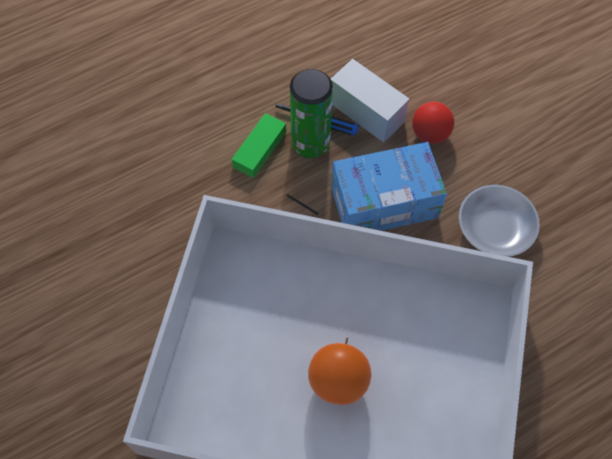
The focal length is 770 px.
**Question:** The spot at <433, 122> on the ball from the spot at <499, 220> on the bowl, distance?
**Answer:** 154 millimetres

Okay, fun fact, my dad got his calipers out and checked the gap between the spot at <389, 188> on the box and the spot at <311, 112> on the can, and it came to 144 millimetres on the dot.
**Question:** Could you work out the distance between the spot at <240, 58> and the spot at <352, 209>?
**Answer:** 353 millimetres

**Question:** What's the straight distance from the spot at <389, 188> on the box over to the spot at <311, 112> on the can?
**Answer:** 144 millimetres

